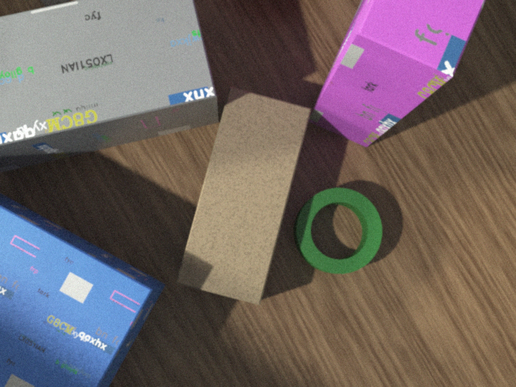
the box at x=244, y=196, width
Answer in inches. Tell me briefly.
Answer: That'd be about 1.8 inches.
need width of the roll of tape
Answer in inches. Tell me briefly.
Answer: Somewhere near 1.9 inches.
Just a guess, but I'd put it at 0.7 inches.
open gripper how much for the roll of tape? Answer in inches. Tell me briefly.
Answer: That'd be about 1.9 inches.
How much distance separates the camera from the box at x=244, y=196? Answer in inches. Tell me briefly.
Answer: Around 16.3 inches.
